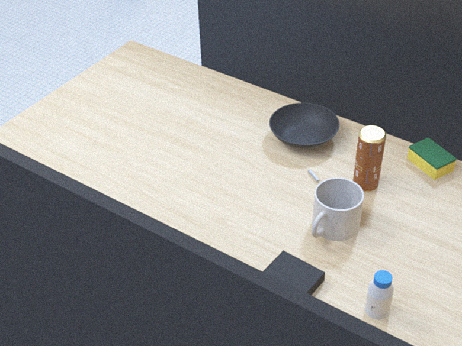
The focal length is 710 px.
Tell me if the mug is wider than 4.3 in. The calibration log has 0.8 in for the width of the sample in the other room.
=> No
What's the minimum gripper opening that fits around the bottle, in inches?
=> 1.6 in
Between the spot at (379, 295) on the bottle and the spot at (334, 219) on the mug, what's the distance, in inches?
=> 7.7 in
